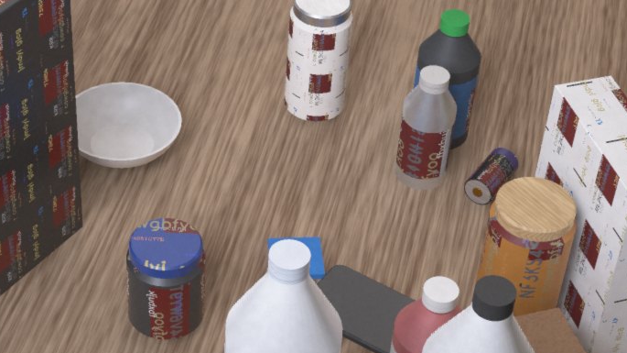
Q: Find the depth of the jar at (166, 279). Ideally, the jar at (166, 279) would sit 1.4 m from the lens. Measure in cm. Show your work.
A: True size ≈ 7.1 cm
Edge pixels: (126, 278), (204, 278)
Size in pixels = 204 - 126 = 78 px
Focal length ≈ 1540 px
Depth = focal length × true size / size in pixels = 1540 × 7.1 / 78 = 140.2 cm
